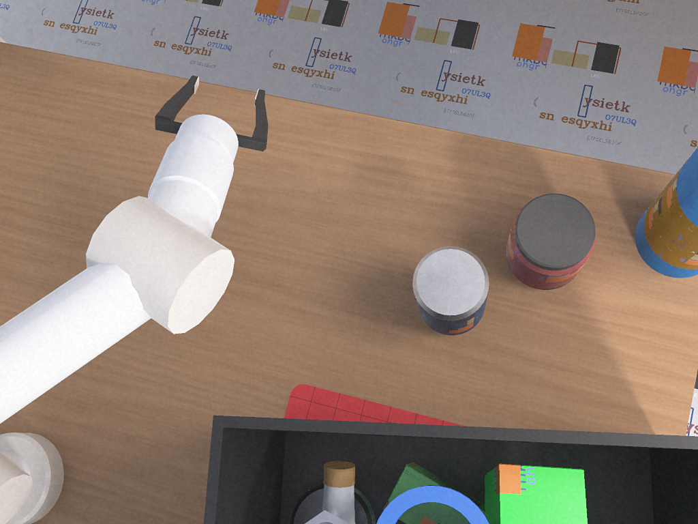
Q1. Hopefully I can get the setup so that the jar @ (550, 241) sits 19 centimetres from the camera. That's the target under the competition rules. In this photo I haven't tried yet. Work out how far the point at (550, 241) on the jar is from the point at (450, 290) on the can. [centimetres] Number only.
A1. 11.1

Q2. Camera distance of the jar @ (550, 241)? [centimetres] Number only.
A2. 69.8

